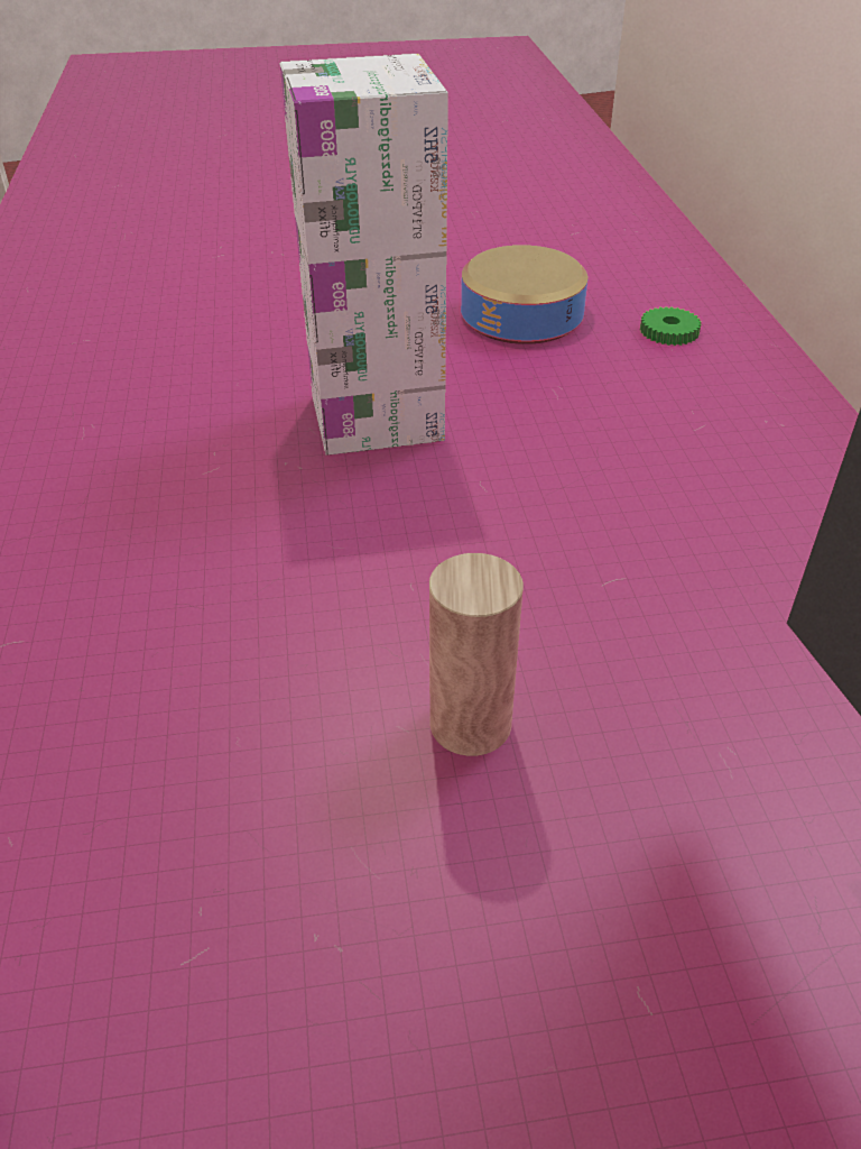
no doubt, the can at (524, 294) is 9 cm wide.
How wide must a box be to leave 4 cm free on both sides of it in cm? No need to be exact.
17
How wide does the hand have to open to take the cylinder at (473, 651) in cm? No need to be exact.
4
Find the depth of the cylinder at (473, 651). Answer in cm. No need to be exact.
39
